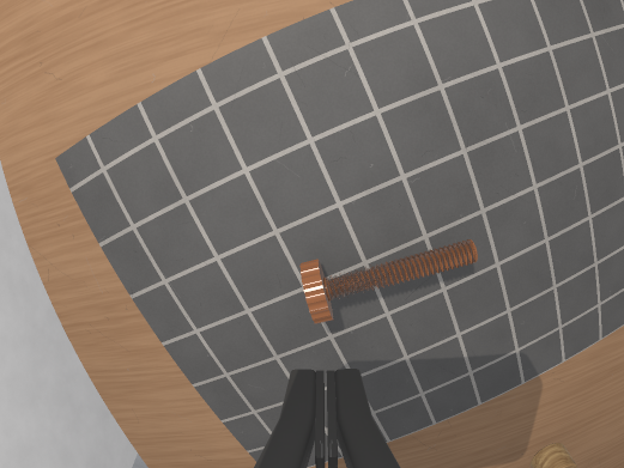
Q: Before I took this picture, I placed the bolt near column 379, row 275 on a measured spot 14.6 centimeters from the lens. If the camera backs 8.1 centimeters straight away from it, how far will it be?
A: 22.7 centimeters
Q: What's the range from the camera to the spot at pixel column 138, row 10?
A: ~12.6 centimeters
